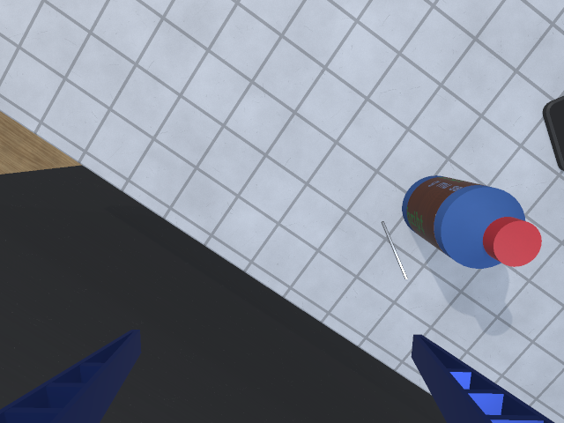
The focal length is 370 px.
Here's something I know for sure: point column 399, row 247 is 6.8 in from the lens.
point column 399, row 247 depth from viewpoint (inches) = 6.8
